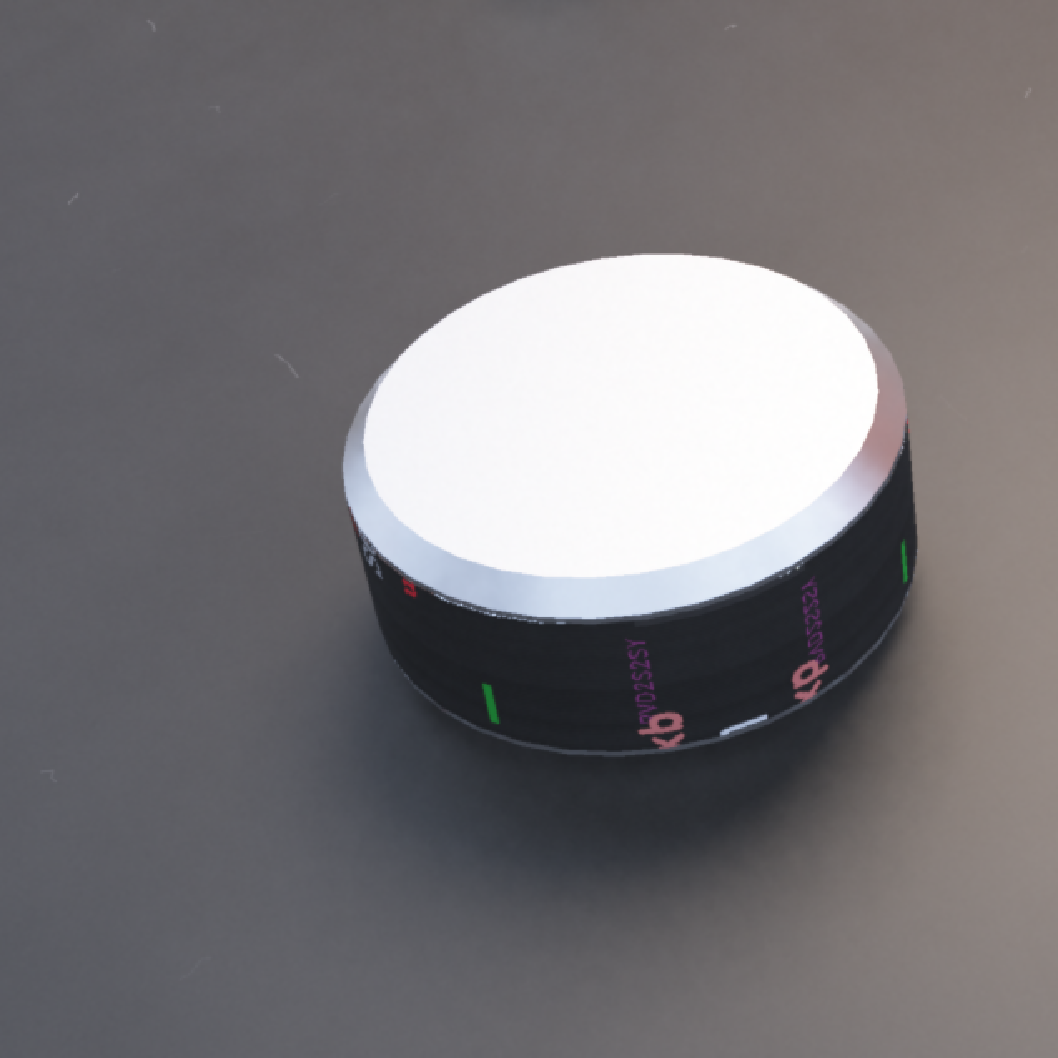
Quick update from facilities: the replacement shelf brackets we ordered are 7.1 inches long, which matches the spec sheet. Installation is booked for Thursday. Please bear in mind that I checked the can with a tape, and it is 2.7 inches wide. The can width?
2.7 inches.

